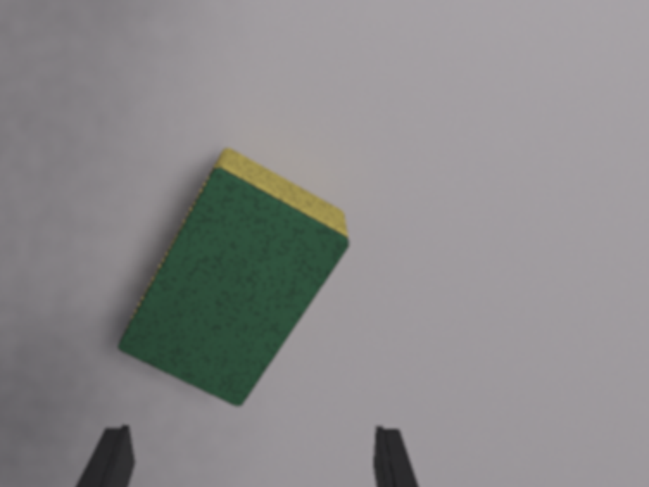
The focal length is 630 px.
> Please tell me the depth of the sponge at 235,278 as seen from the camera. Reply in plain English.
27.5 cm, roughly.
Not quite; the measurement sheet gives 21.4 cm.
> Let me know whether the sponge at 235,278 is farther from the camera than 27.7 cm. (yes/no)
no
